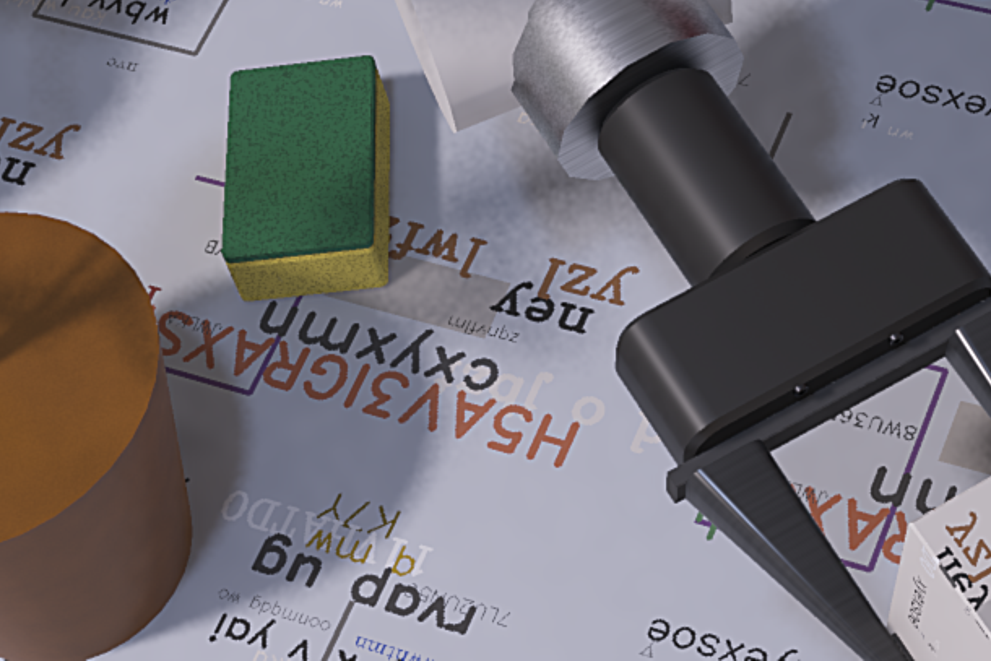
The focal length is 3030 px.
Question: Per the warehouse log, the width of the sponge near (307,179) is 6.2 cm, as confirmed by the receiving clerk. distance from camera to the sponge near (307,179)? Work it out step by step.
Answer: Physical span: about 6.2 cm (your figure)
Edge pixels: (225, 178), (389, 178)
Span in the image = 389 - 225 = 164 px
Distance = focal length * physical span / span in the image = 3030 * 6.2 / 164 = 114.5 cm
